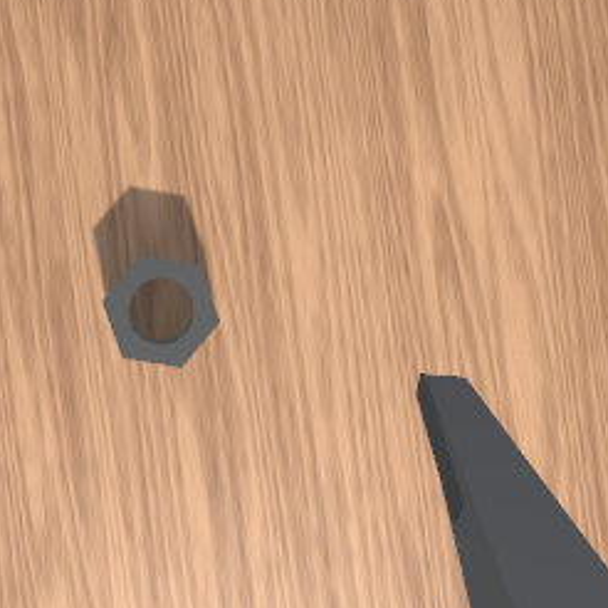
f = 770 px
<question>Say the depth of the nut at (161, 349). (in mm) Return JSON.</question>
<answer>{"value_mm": 235}</answer>
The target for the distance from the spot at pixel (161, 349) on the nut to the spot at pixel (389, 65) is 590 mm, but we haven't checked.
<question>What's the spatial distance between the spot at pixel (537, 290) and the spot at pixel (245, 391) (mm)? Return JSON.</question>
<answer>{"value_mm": 106}</answer>
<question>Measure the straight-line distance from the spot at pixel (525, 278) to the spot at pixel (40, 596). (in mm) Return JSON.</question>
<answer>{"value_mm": 192}</answer>
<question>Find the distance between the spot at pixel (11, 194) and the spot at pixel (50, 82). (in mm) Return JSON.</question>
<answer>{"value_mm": 39}</answer>
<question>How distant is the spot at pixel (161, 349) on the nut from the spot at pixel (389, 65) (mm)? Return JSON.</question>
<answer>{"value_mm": 123}</answer>
